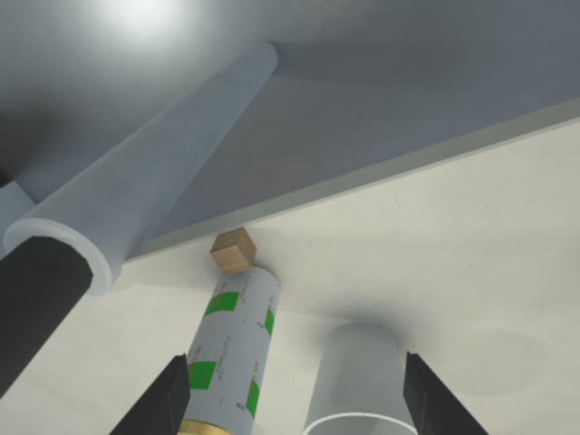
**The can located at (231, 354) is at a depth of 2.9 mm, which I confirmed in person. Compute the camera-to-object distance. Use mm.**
It looks closer to 227 mm, so I'd double-check that 2.9 mm.

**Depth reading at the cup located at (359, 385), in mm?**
263 mm from the camera.

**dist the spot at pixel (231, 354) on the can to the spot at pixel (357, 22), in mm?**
975 mm or so.

